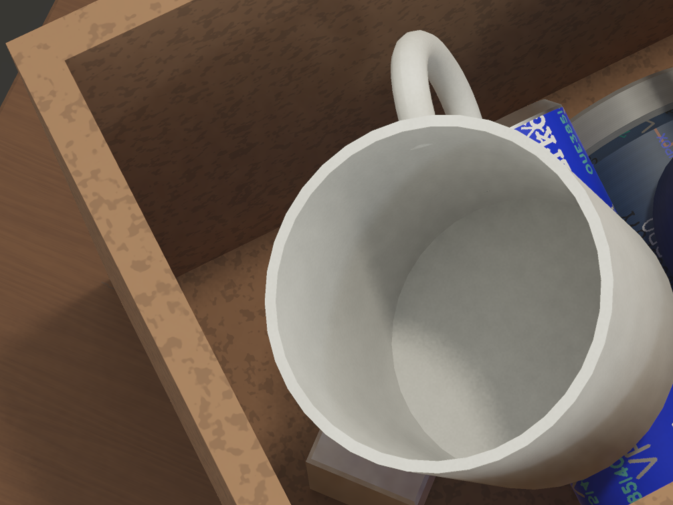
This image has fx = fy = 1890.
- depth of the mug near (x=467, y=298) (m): 0.58
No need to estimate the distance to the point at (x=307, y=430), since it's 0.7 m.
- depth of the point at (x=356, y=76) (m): 0.62
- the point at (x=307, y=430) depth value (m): 0.7
